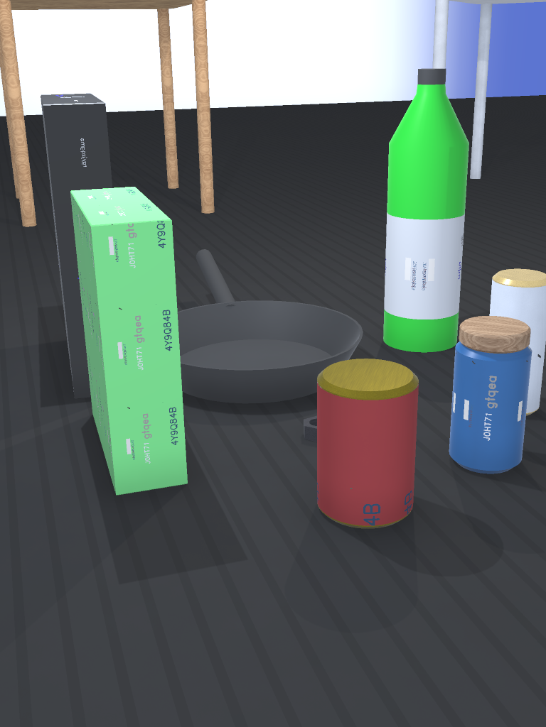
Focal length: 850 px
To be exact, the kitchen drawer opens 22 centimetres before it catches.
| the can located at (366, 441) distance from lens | 60 centimetres |
